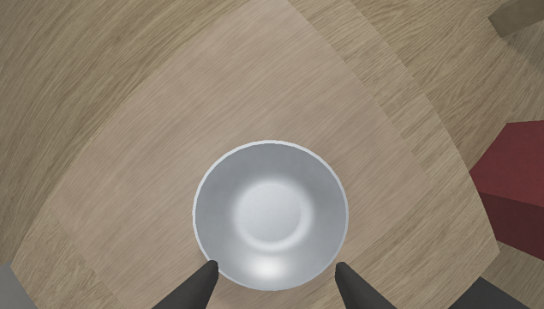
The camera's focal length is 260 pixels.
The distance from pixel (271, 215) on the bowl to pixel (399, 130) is 189 mm.
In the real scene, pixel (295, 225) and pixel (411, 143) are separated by 179 mm, point to point.
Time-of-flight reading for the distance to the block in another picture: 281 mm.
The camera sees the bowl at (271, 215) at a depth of 286 mm.
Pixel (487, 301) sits 361 mm from the camera.
